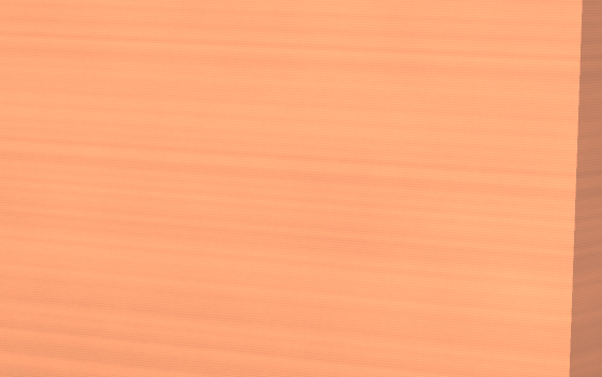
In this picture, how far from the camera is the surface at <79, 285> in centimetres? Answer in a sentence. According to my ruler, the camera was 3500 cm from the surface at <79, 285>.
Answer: It looks closer to 60.3 cm, so I'd double-check that 3500 cm.
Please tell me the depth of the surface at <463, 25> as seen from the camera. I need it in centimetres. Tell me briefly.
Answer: Estimated at 55.7 cm.
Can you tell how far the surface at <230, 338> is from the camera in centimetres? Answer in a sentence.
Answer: It's roughly 58.6 cm from the lens.
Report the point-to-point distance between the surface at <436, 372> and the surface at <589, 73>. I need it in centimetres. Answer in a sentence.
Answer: They're about 6.4 cm apart.
